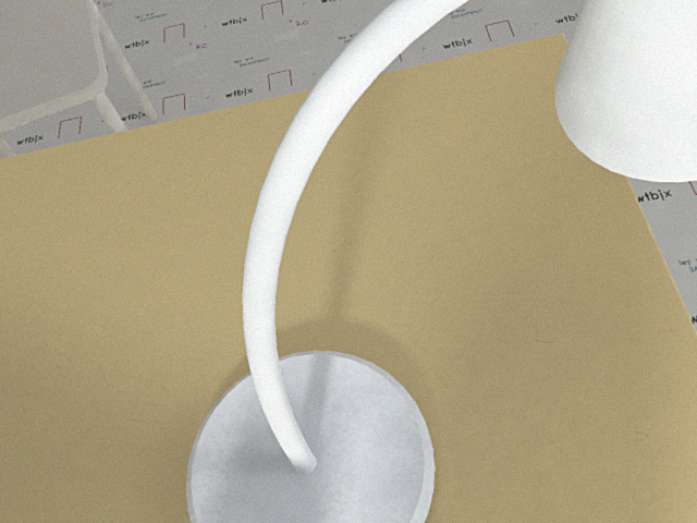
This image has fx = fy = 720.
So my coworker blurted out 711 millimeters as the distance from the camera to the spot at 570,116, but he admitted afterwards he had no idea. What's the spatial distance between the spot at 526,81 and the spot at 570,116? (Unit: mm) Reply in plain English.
The straight-line distance between the spot at 526,81 and the spot at 570,116 is 285 mm.
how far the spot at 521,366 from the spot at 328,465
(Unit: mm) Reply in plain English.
In the real scene, the spot at 521,366 and the spot at 328,465 are separated by 135 mm, point to point.
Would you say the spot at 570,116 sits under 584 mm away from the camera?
yes
